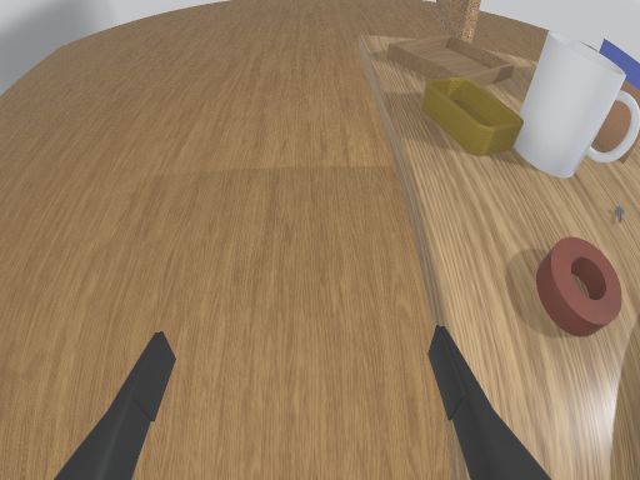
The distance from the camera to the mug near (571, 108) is 18.4 cm.
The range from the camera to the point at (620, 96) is 16.5 cm.
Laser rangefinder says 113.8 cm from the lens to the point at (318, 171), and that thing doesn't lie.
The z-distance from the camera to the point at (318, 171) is 113.8 cm.
